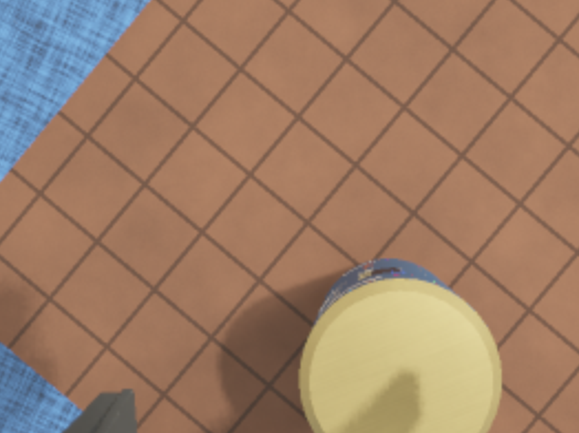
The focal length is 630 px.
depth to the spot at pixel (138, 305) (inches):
13.7
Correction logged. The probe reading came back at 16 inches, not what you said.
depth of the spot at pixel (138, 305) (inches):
16
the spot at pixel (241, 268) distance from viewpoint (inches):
15.7
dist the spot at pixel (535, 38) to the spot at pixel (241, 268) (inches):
9.1
